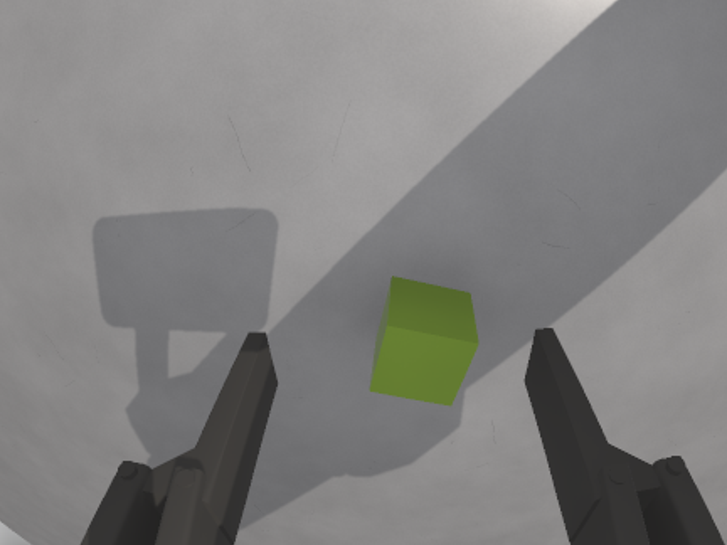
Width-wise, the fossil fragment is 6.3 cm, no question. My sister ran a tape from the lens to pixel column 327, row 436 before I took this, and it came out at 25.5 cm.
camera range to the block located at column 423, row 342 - 16.5 cm
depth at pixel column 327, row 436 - 25.5 cm
